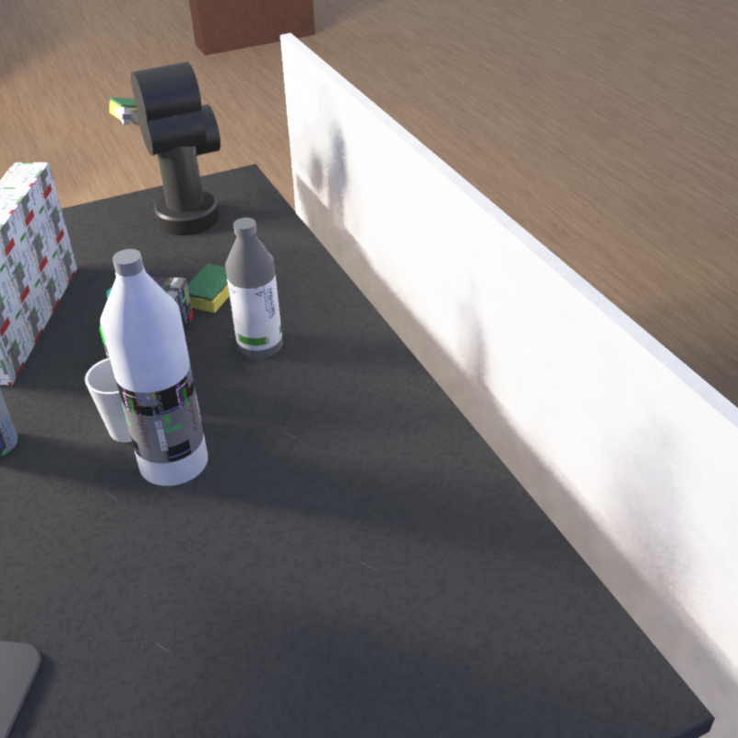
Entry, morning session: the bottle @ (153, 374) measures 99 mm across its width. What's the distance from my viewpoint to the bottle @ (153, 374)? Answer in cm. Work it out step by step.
Actual size = 9.9 cm, as given
Opposite edges: (115, 376), (188, 357)
Apparent size = sqrt((188 - 115)^2 + (376 - 357)^2) = 75 px
Focal length: about 910 px
Depth = focal length * actual size / apparent size = 910 * 9.9 / 75 = 120.1 cm
